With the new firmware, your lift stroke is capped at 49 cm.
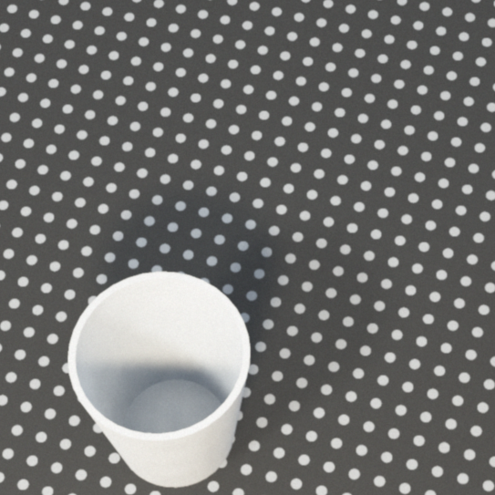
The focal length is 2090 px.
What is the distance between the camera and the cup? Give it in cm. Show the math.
Real size ≈ 7.8 cm
Edges: (99, 425), (241, 320)
Size in pixels = √((241 − 99)² + (425 − 320)²) = 177 px
Depth = focal length × real size / size in pixels = 2090 × 7.8 / 177 = 92.1 cm
